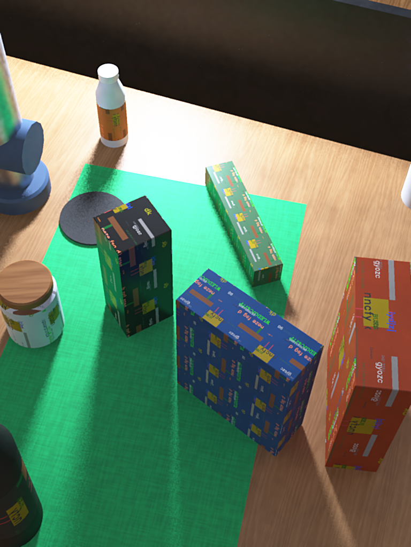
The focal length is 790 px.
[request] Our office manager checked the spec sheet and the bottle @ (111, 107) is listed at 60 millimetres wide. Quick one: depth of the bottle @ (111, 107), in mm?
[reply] approx. 1643 mm
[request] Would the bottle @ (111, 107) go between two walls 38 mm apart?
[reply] nope
